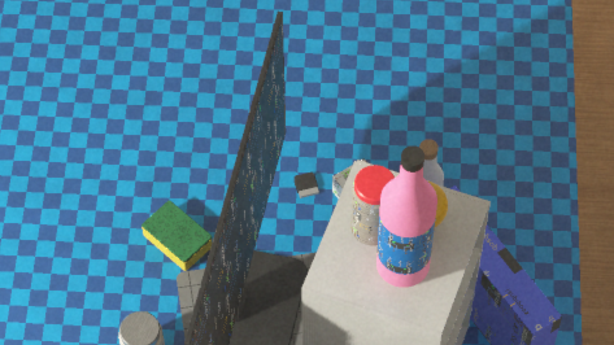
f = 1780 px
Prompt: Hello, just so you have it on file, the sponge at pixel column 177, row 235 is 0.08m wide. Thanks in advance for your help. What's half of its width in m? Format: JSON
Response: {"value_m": 0.04}

